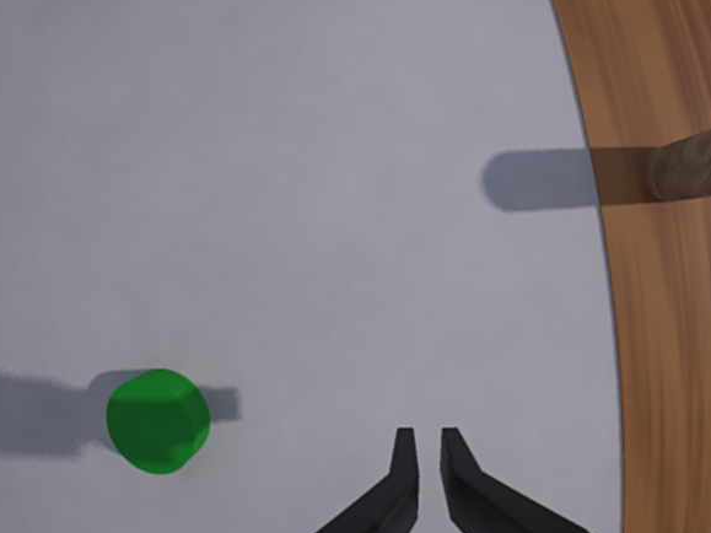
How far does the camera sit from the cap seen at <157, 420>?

The depth is 6.5 in.

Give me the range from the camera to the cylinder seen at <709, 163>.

Close to 4.6 in.

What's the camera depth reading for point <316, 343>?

Its depth is about 6.9 in.

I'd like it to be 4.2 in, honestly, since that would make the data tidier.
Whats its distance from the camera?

About 6.9 in from the camera.

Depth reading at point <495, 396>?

6.7 in.

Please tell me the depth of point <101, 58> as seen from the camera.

It's about 7.1 in away.

